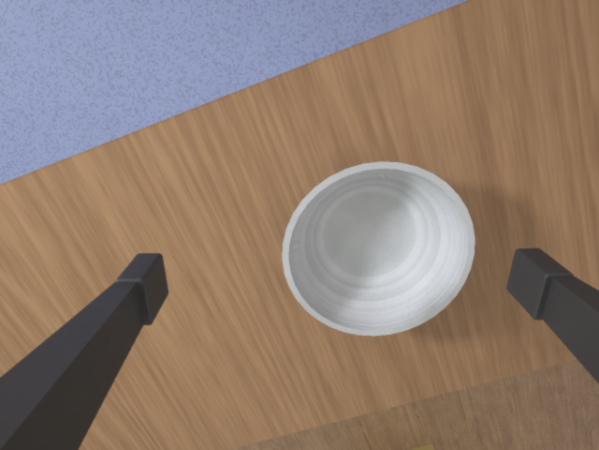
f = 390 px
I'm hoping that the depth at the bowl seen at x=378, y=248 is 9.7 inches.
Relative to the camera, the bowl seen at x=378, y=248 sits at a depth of 8 inches.
